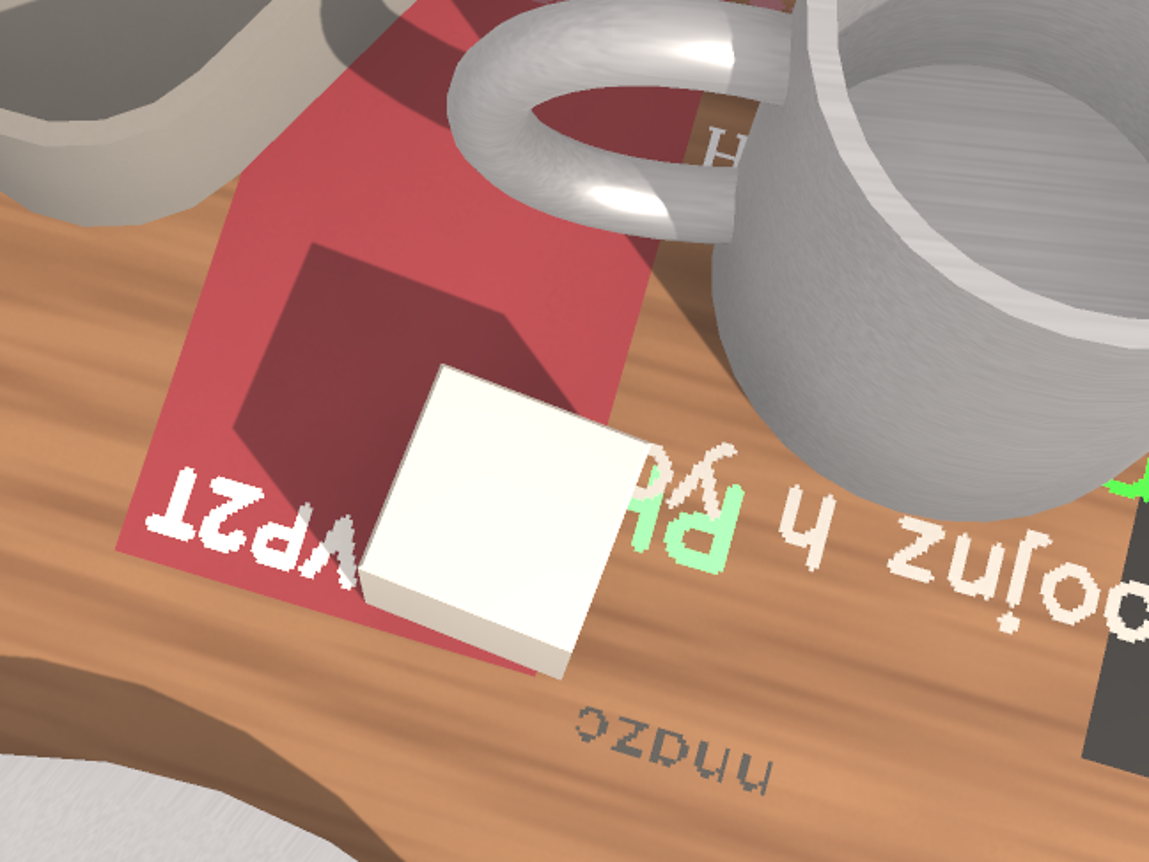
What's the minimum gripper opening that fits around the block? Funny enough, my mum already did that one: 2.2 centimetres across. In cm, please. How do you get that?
Real span ≈ 2.2 cm (given)
There's nothing to calculate: the width is 2.2 cm.
